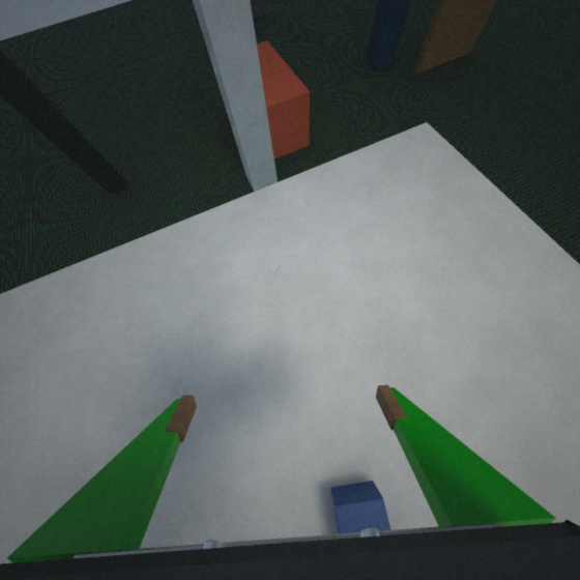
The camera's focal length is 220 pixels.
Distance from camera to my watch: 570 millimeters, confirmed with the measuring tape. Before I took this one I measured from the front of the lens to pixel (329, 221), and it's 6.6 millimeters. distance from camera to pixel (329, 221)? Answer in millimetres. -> About 313 millimeters, going by the photo. Is 6.6 millimeters a typo?
